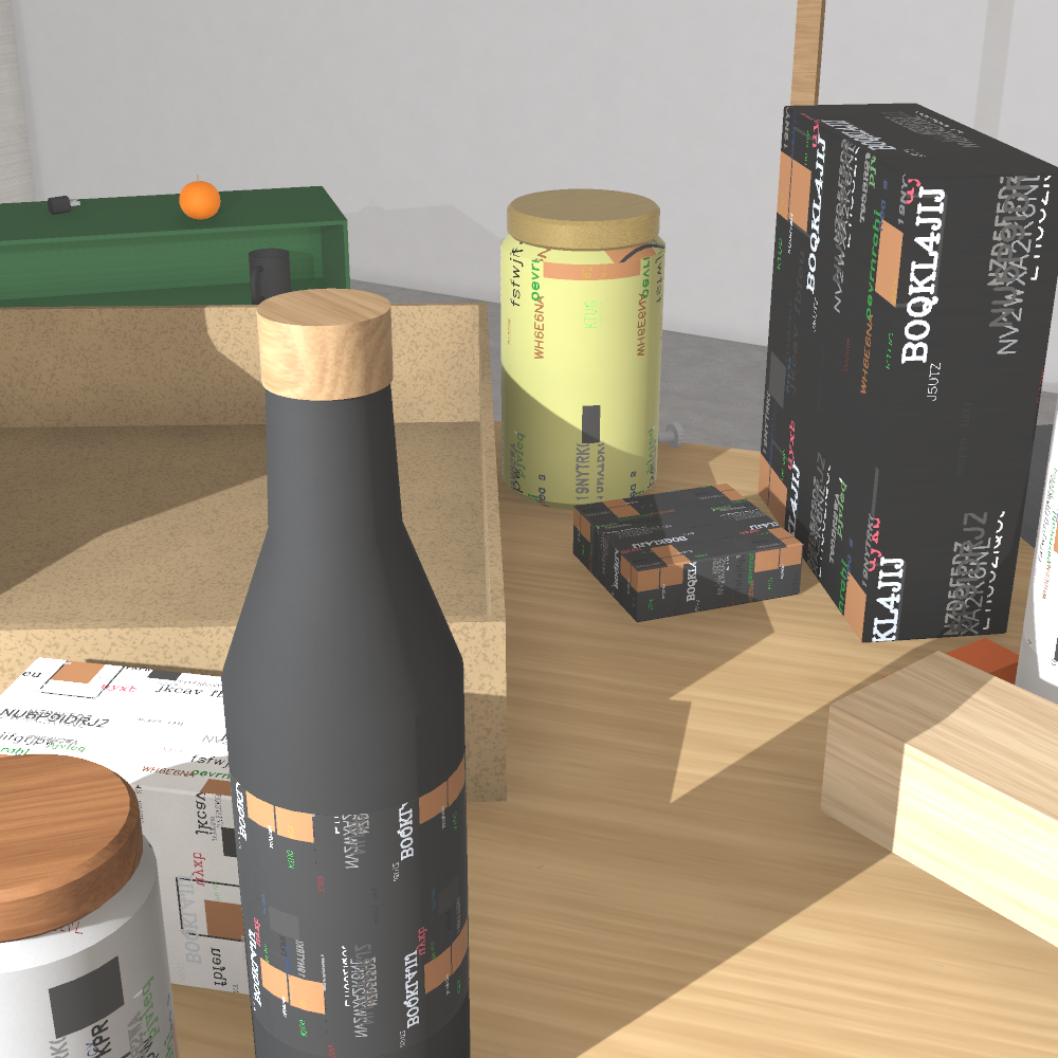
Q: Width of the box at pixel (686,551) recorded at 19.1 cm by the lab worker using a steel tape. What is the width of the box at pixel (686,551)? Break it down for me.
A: True span = 19.1 cm (as stated)
Answer: 19.1 cm
